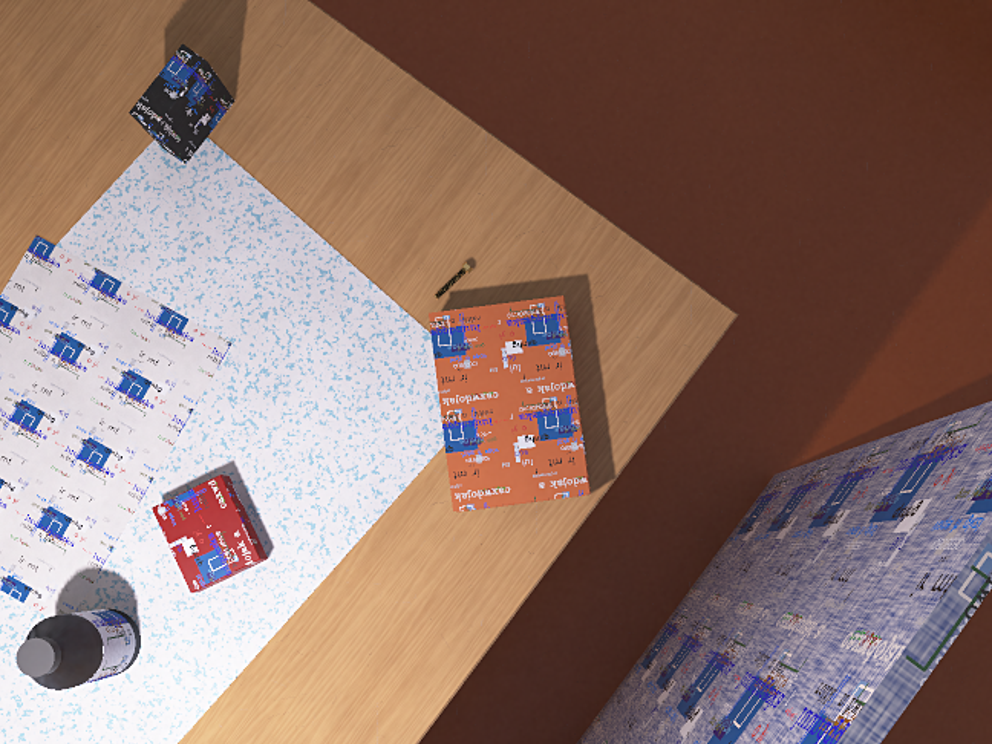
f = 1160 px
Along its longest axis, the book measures 18 cm.
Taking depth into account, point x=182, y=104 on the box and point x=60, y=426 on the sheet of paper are 31 cm apart.
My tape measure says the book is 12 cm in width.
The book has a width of 12 cm.
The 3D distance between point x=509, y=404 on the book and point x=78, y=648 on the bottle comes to 40 cm.
